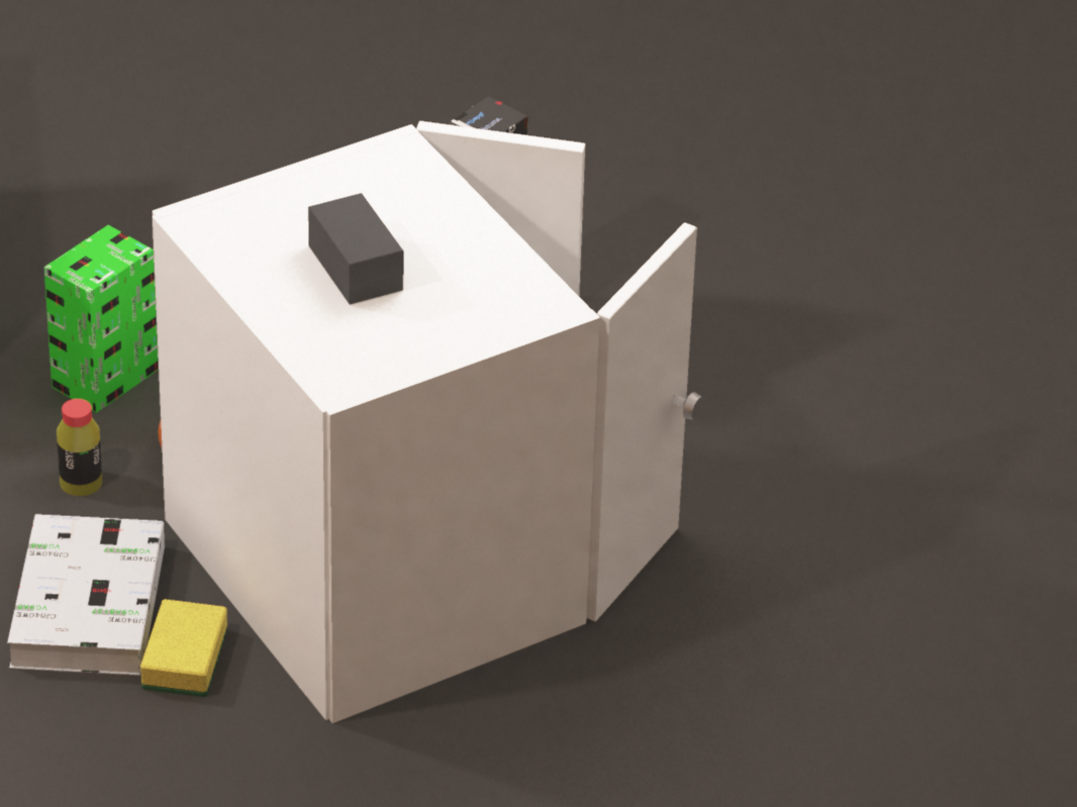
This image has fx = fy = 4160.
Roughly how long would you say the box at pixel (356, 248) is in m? 0.11 m
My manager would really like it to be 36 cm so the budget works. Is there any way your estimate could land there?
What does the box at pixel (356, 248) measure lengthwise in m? 0.11 m
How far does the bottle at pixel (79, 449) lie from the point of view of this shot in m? 4.27 m
